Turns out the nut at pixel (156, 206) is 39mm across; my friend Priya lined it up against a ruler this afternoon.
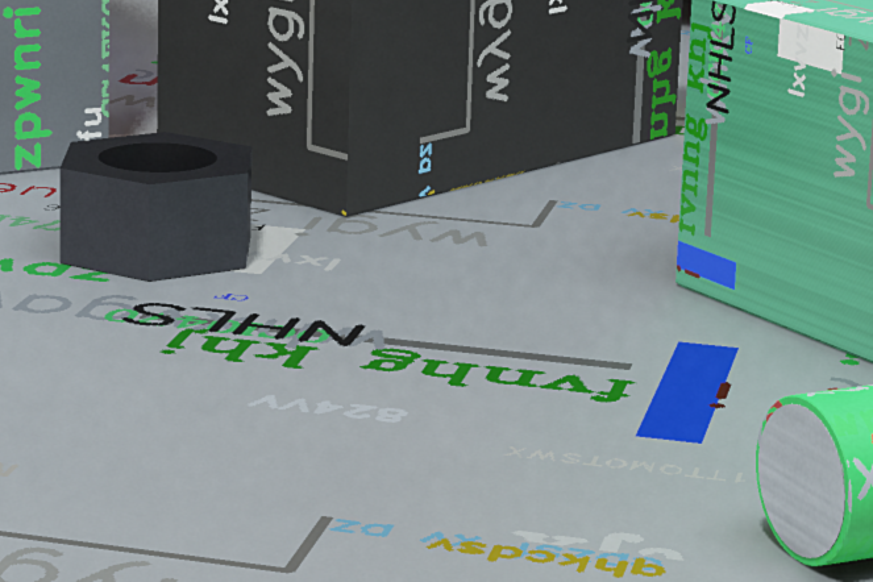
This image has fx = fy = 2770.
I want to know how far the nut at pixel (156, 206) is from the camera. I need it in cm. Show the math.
Actual size ≈ 3.9 cm (from the question)
Edge pixels: (59, 206), (250, 206)
Apparent size = 250 − 59 = 191 px
Depth = focal length × actual size ÷ apparent size = 2770 × 3.9 ÷ 191 = 56.6 cm
